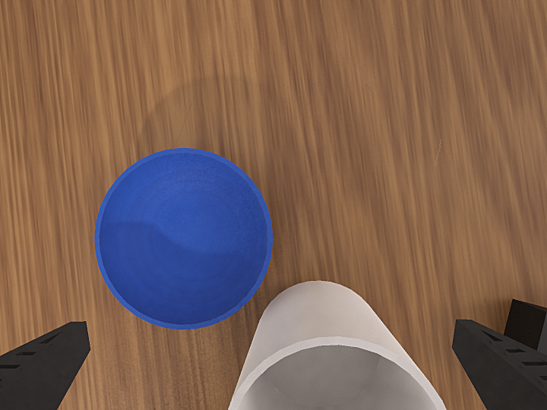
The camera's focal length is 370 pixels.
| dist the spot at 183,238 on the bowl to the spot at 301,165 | 0.092 m. |
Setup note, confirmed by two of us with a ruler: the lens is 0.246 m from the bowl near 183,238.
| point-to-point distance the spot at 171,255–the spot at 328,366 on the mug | 0.125 m. |
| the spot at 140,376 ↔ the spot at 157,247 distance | 0.088 m. |
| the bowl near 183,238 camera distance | 0.246 m. |
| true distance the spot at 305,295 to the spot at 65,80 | 0.219 m. |
